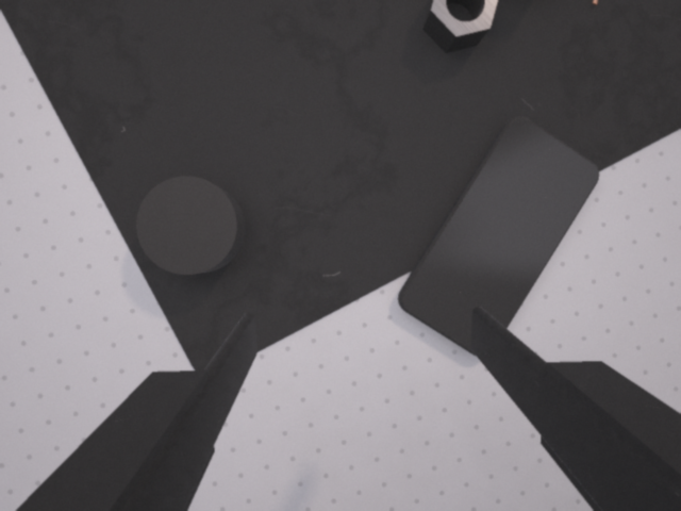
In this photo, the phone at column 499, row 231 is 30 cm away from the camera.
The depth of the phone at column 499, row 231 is 30 cm.
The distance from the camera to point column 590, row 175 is 30.3 cm.
